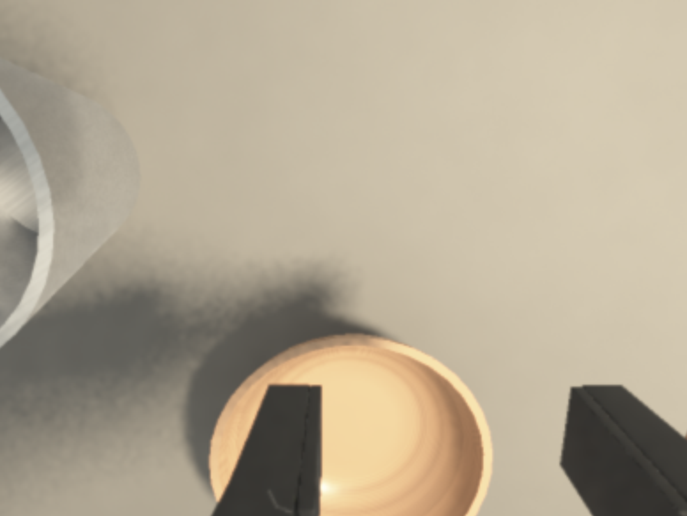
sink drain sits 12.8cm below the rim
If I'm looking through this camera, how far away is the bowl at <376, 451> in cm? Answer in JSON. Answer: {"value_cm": 20.7}
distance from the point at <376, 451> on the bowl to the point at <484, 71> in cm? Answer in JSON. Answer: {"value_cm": 15.3}
